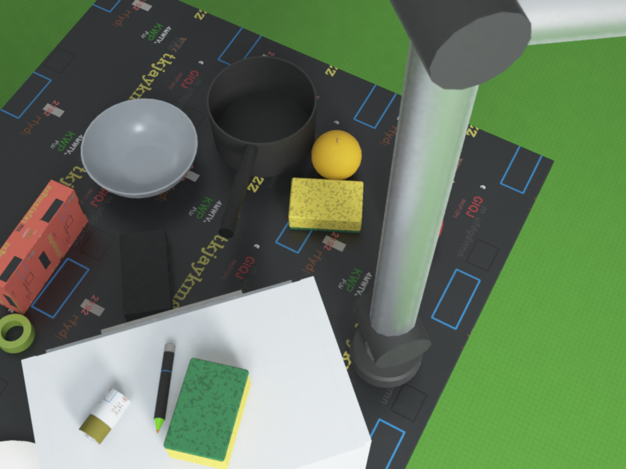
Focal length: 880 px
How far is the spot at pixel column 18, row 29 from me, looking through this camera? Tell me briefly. About 109.5 in from the camera.
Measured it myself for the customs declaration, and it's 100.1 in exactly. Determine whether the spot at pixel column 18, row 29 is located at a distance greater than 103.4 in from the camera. no
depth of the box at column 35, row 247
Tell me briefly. 44.9 in.
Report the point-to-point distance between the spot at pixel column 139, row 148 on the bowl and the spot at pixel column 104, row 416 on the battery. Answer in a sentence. It comes to 23.4 in.
